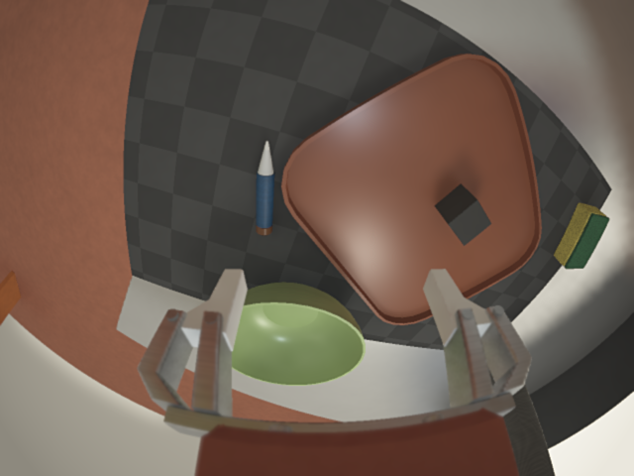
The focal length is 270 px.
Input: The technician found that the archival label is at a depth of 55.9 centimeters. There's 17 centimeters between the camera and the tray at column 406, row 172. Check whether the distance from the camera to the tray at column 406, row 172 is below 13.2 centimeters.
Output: nope
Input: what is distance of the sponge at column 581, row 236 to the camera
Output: 17.3 centimeters
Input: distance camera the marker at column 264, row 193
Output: 17 centimeters
